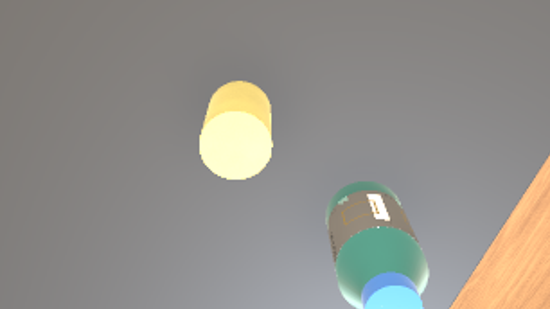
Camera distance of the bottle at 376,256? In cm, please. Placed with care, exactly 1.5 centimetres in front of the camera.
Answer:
That 1.5 centimetres doesn't fit this picture. I'd estimate 35.9 centimetres.
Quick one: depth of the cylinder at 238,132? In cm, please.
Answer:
Its depth is about 35.7 centimetres.
